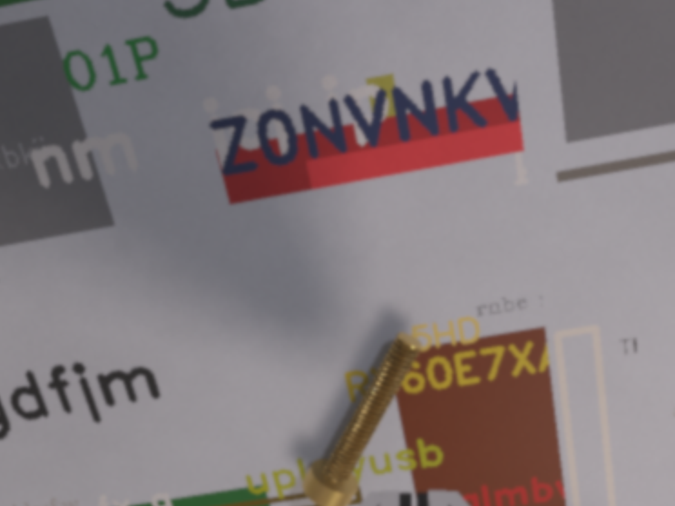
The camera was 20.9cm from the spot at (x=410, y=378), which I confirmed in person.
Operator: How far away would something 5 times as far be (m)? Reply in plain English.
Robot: Going by the figure you gave, it's 1.045 metres.
